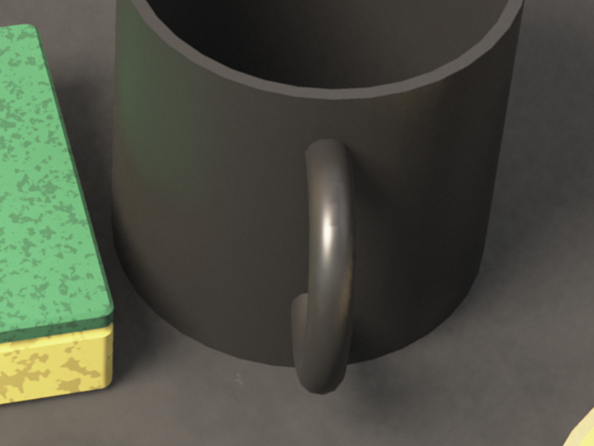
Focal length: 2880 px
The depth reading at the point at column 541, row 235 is 70.3 cm.
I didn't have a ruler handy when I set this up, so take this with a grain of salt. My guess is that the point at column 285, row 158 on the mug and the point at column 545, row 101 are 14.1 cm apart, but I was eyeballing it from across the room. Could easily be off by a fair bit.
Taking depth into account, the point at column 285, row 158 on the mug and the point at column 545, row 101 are 13.4 cm apart.
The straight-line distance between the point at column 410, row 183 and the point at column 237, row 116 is 4.4 cm.
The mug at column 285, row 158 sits 61.9 cm from the camera.
